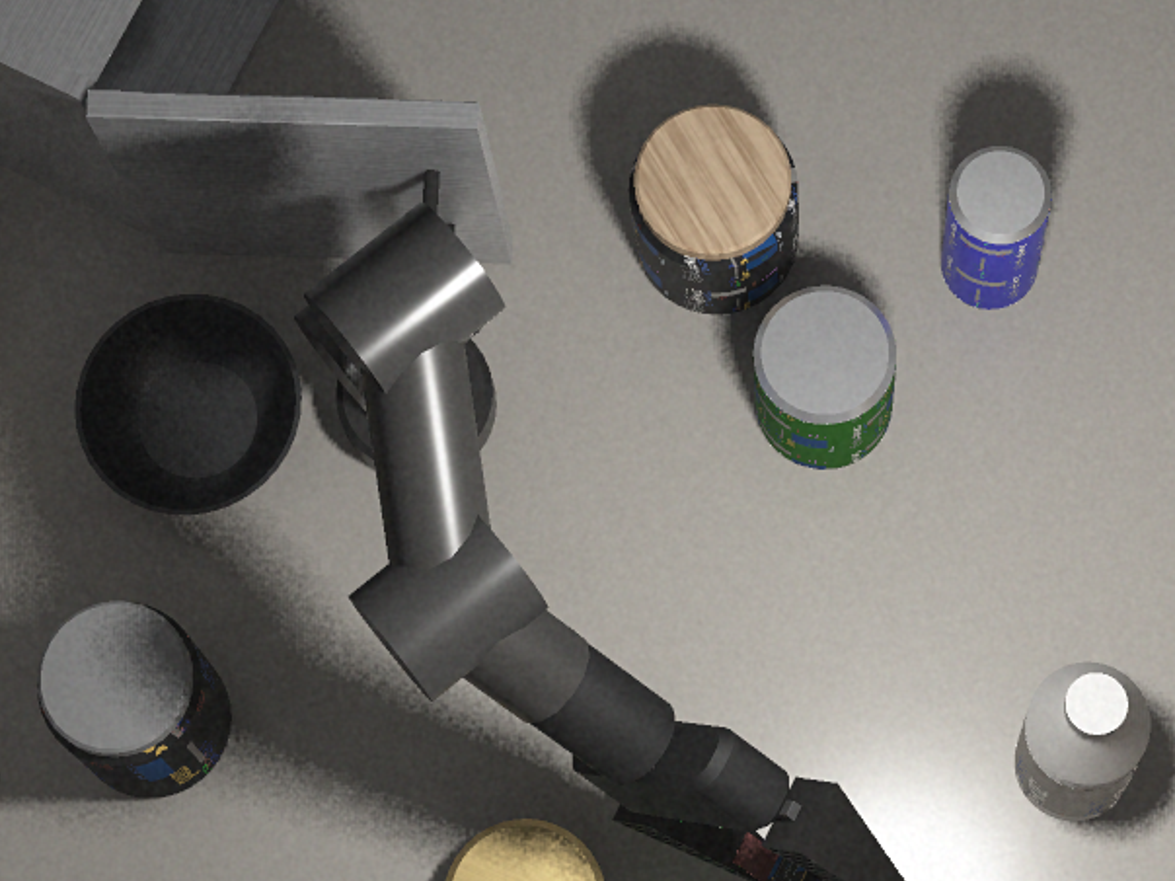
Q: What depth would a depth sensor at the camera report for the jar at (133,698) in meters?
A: about 1.99 metres
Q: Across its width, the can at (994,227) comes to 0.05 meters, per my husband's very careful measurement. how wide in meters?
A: 0.05 metres
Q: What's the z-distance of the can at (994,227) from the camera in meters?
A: about 2.04 metres
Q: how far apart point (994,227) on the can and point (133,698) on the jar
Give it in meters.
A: about 0.5 metres
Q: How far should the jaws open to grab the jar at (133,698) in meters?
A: about 0.08 metres
